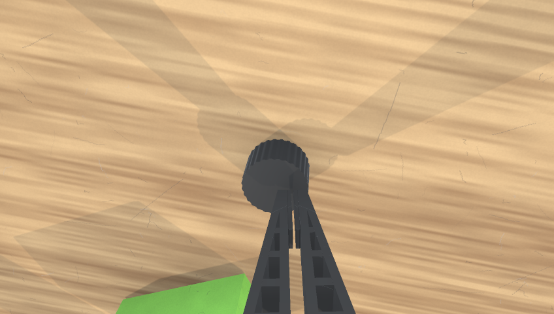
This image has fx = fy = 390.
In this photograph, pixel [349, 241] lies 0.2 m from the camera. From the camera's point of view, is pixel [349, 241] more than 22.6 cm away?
Nope

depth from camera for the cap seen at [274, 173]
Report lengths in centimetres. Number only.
16.2

